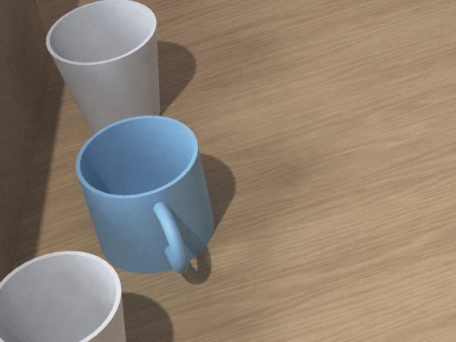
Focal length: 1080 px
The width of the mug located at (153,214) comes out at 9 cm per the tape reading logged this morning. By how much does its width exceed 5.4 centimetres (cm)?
Going by the figure you gave, it's 3.6 centimetres.

